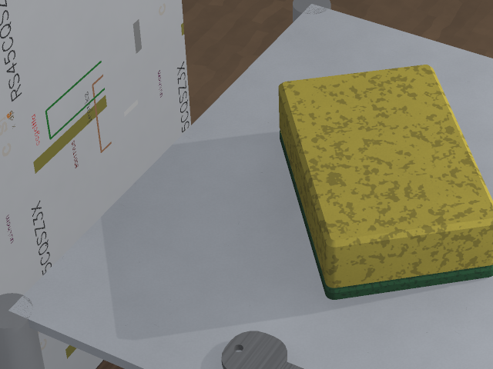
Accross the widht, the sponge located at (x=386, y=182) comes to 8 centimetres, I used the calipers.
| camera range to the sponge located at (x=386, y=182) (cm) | 59.2 |
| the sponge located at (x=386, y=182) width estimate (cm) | 8 |
